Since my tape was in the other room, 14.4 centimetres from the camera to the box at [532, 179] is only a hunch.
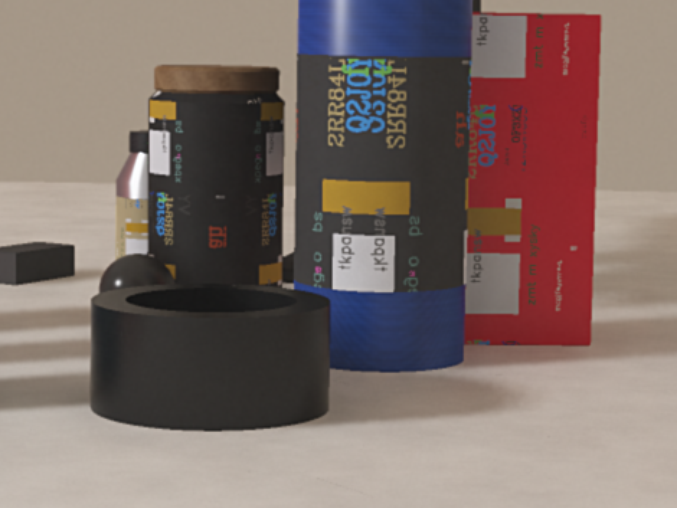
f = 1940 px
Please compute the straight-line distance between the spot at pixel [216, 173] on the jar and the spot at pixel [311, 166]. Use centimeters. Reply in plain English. Straight-line distance, the spot at pixel [216, 173] on the jar to the spot at pixel [311, 166]: 16.1 centimeters.
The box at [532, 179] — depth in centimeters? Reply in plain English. Measured from the camera, the box at [532, 179] is 103.3 centimeters away.
